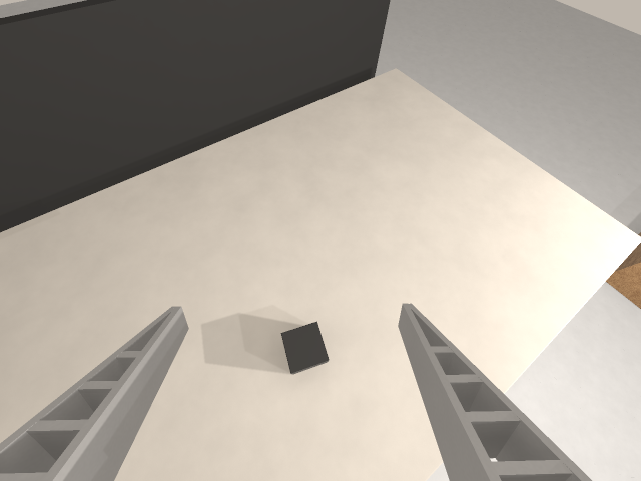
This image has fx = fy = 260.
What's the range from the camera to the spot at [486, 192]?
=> 48.5 centimeters
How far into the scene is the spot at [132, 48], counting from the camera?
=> 40.9 centimeters
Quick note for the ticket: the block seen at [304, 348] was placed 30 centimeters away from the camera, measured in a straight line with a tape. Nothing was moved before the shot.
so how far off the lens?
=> 30 centimeters
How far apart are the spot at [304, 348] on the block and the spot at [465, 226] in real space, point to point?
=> 33.4 centimeters
